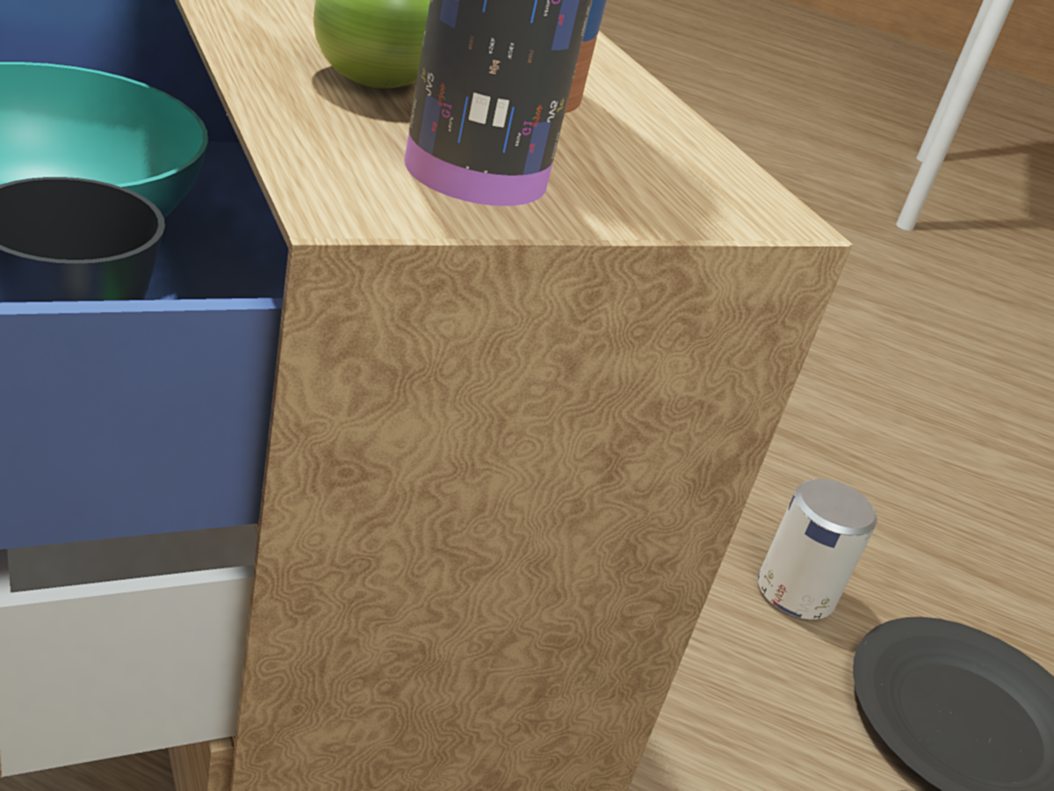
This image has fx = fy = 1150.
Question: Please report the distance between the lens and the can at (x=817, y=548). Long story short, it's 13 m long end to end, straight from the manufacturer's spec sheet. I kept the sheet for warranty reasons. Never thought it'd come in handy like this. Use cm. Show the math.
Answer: 13 m can't be right, so I'll go by the picture.
True size ≈ 12.7 cm
Edges: (783, 612), (847, 485)
Size in the image = √((847 - 783)² + (612 - 485)²) = 142 px
Depth = focal length · true size / size in the image = 1150 · 12.7 / 142 = 102.9 cm
